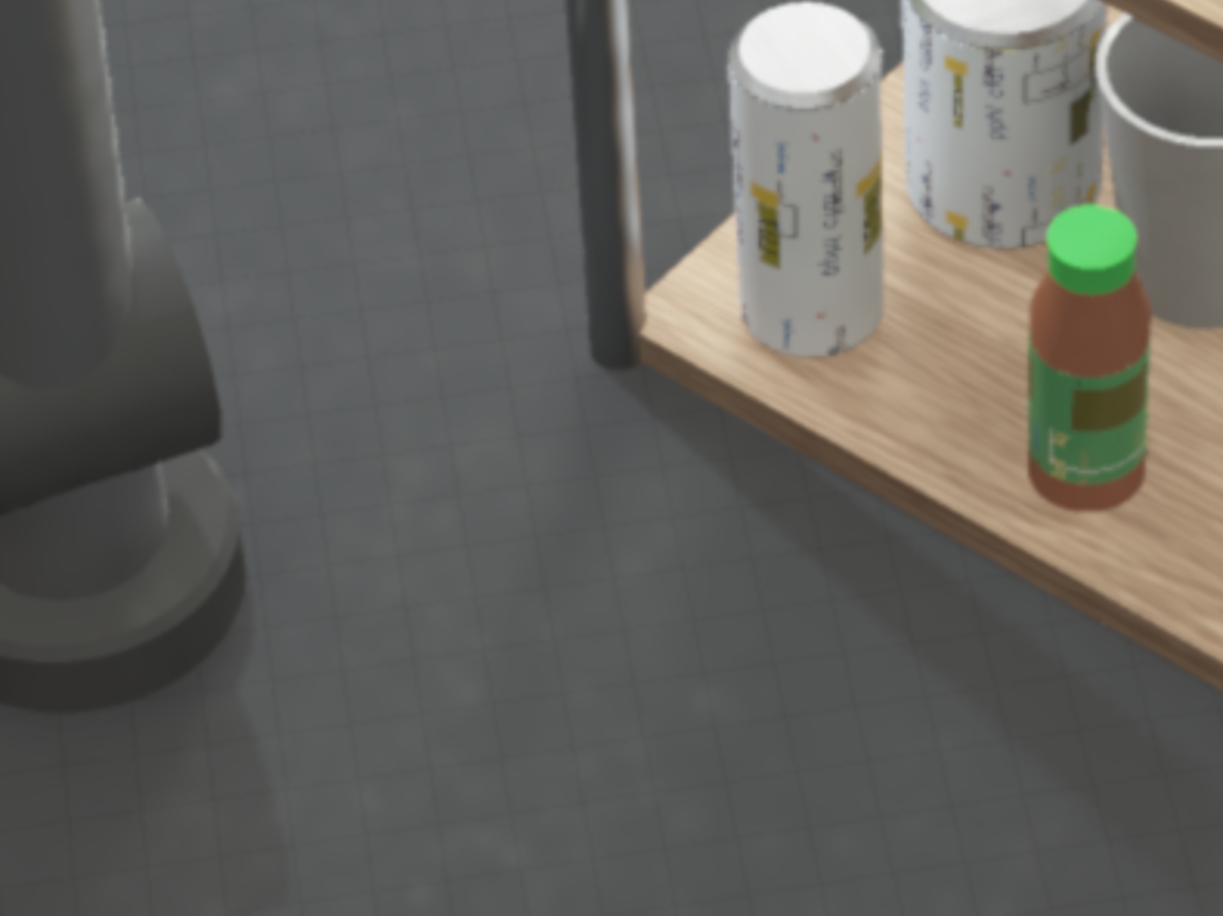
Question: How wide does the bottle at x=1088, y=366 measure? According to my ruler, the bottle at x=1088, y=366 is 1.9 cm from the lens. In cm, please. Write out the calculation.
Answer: 1.9 cm can't be right, so I'll go by the picture.
Depth ≈ 187.7 cm
Edges: (1029, 360), (1147, 360)
Size in pixels = 1147 - 1029 = 118 px
Focal length ≈ 5430 px
Real size = depth * size in pixels / focal length = 187.7 * 118 / 5430 = 4.1 cm
